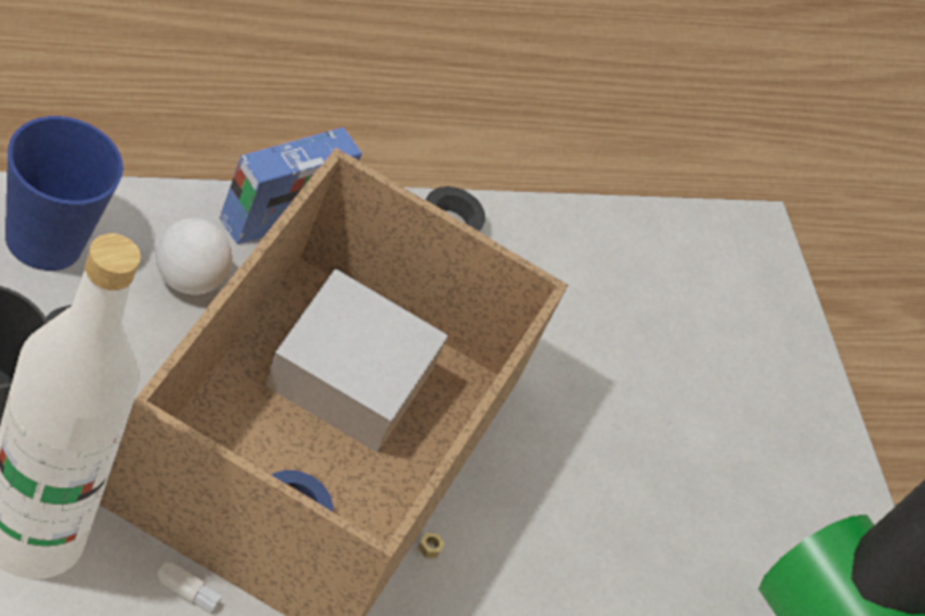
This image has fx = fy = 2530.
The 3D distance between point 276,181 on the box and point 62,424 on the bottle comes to 0.39 m.
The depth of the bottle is 1.58 m.
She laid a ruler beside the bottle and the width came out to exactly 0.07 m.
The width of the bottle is 0.07 m.
